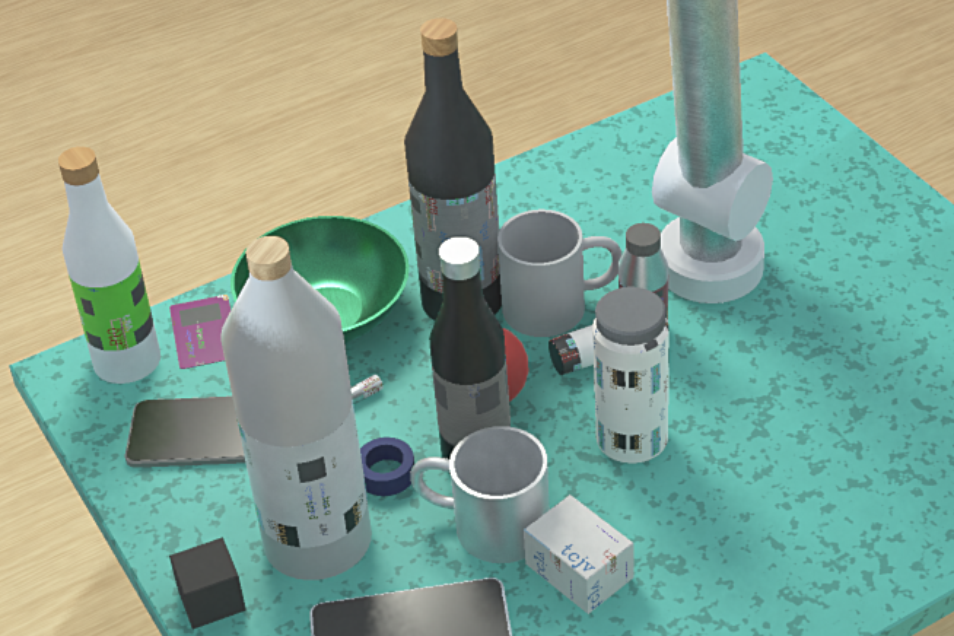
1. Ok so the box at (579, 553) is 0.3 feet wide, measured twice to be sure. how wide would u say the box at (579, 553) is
0.3 feet
